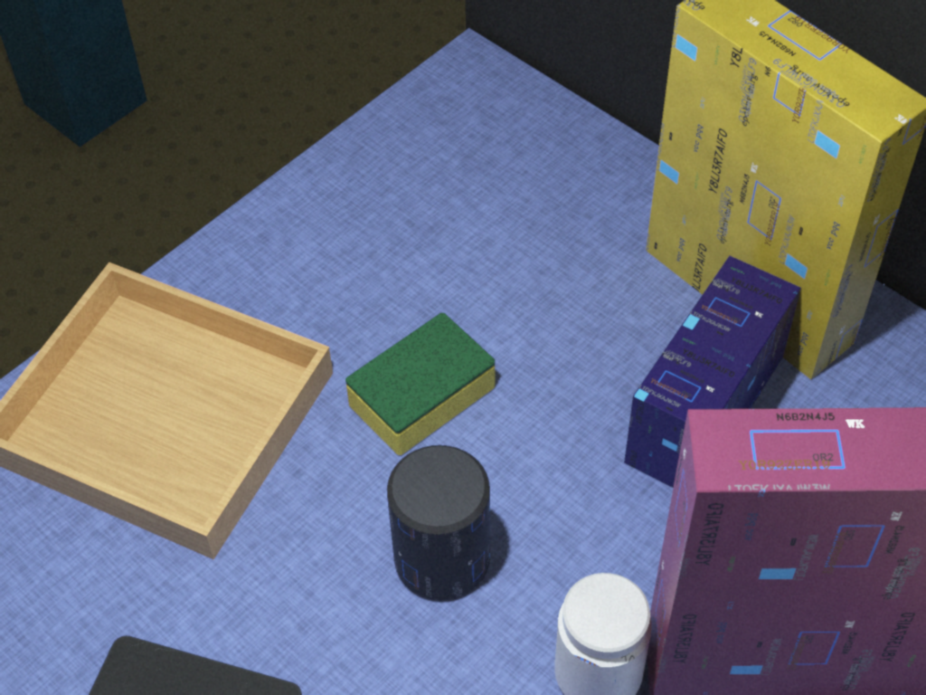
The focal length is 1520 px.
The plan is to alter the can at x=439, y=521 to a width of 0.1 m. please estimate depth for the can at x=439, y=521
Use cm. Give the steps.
Real span ≈ 7.1 cm
Endpoints: (390, 523), (489, 523)
Apparent span = 489 - 390 = 99 px
Depth = focal length * real span / apparent span = 1520 * 7.1 / 99 = 109.0 cm
